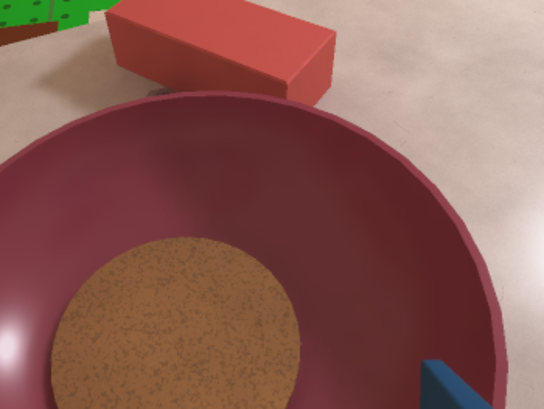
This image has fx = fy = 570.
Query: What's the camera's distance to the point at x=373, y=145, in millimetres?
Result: 209 mm.
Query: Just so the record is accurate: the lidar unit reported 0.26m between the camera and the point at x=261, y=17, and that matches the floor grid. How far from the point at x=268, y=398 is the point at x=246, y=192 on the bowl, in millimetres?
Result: 78 mm.
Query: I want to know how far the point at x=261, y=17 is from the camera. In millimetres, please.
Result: 260 mm.
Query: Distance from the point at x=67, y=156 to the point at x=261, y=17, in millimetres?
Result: 114 mm.
